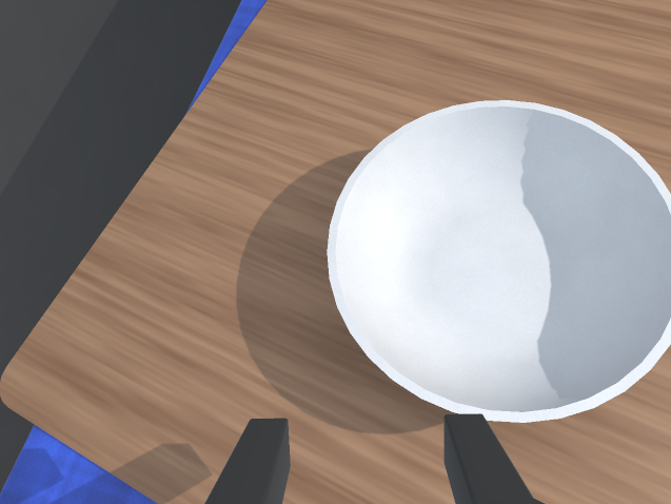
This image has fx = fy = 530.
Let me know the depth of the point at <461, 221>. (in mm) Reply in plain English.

Around 210 mm.

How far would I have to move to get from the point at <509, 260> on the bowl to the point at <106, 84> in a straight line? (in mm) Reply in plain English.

647 mm or so.

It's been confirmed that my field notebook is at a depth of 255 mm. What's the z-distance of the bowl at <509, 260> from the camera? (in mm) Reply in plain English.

The camera is 200 mm from the bowl at <509, 260>.

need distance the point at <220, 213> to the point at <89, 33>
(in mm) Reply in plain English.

Around 538 mm, point to point.

